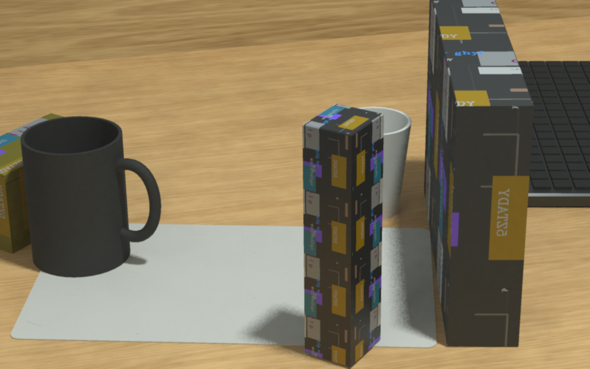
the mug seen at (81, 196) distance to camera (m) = 1.132
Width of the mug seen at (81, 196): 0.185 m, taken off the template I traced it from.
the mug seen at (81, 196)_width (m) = 0.185
